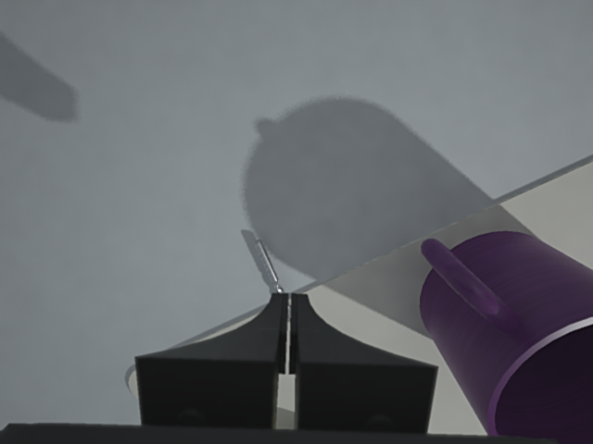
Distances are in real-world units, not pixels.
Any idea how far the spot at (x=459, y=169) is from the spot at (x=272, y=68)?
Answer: 4.4 in
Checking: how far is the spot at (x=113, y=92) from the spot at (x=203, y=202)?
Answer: 2.8 in
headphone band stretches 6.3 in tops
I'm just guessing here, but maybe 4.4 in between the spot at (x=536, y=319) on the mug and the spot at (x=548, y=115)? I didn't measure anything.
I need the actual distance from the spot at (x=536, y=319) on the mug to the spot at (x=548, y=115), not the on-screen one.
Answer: 4.3 in
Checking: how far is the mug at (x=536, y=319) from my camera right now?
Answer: 5.2 in
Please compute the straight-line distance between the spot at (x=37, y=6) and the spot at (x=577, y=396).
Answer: 13 in
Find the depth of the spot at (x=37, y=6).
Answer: 6.2 in
